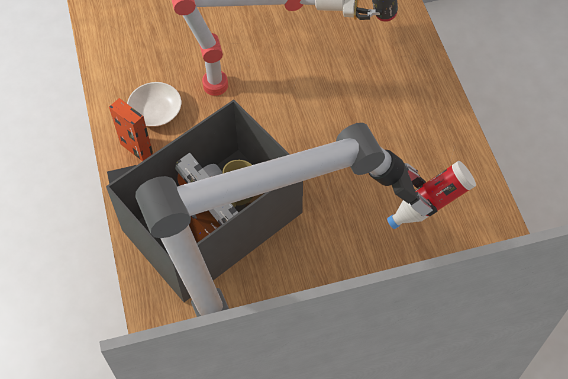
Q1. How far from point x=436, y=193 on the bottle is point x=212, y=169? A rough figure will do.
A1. approx. 61 centimeters

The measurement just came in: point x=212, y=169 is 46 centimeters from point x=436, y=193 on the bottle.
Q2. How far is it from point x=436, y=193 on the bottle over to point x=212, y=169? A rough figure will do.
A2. 46 centimeters

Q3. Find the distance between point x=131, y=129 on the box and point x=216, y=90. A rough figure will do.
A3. approx. 23 centimeters

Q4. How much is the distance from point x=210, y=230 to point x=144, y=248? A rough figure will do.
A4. approx. 13 centimeters

